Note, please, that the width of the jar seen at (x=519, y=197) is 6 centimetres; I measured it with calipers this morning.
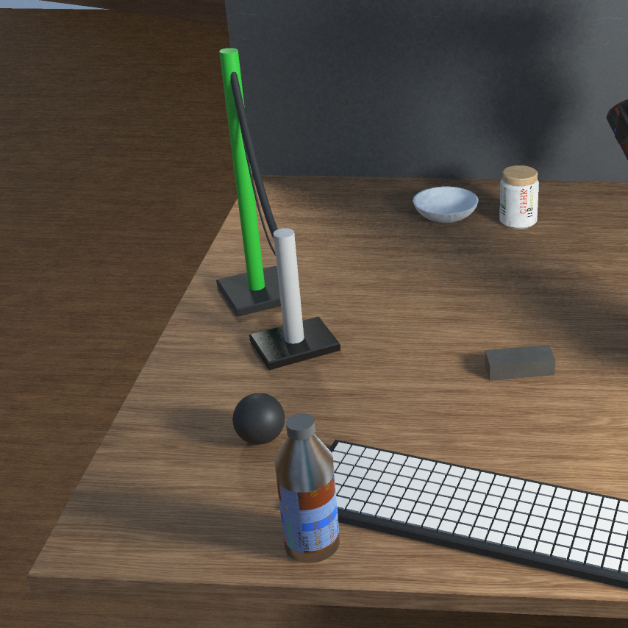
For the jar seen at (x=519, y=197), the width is 6 centimetres.
